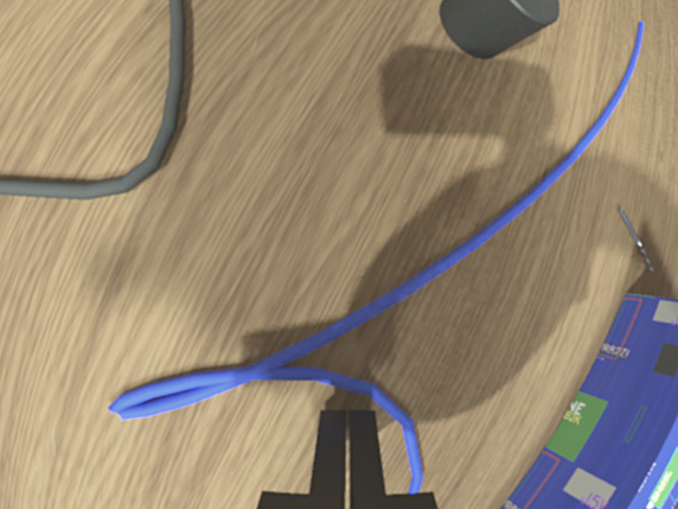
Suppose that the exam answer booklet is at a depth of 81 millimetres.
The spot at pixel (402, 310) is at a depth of 131 millimetres.
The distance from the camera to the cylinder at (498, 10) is 106 millimetres.
